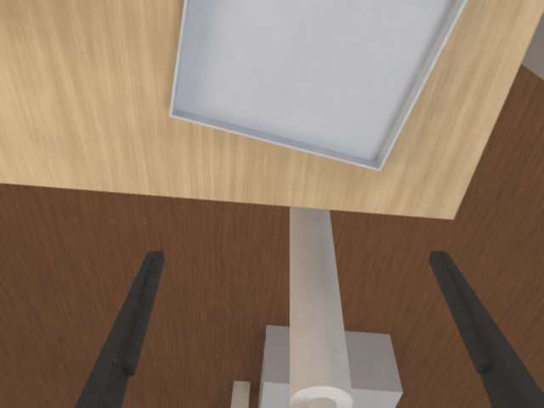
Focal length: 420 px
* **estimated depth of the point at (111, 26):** 0.313 m
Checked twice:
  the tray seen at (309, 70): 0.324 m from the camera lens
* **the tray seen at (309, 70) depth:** 0.324 m
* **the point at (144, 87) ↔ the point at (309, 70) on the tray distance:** 0.135 m
